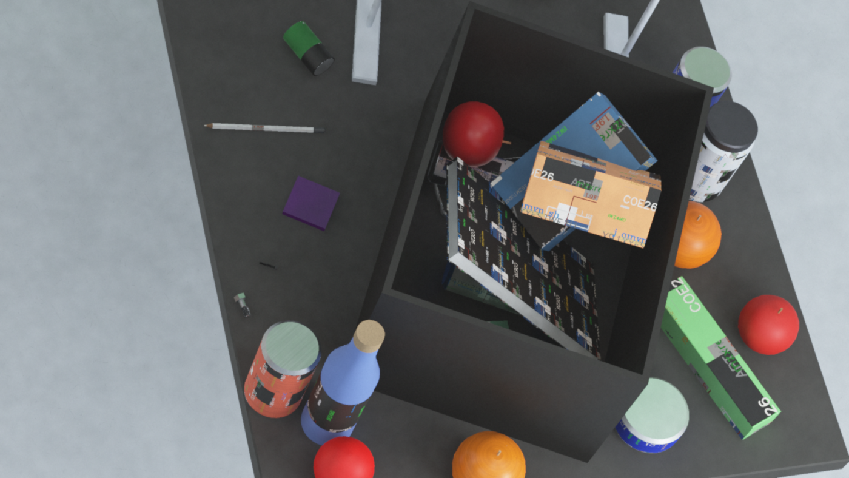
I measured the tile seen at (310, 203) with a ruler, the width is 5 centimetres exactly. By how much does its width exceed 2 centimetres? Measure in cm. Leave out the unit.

3

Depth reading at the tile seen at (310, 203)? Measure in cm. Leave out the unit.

248

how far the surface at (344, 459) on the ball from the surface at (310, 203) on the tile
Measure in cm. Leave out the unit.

33

